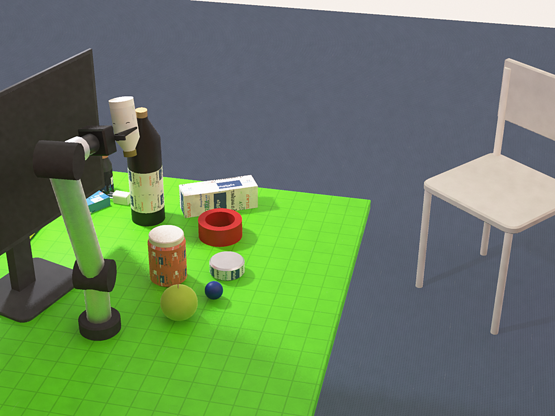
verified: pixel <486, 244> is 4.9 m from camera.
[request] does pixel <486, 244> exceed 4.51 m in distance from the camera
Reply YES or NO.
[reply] YES
